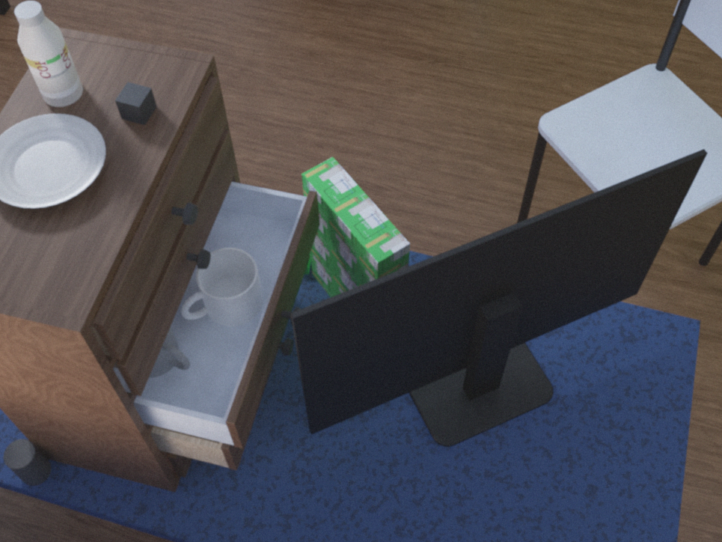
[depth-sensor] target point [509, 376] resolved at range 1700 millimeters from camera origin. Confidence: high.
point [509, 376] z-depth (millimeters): 1700
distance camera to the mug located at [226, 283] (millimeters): 1522
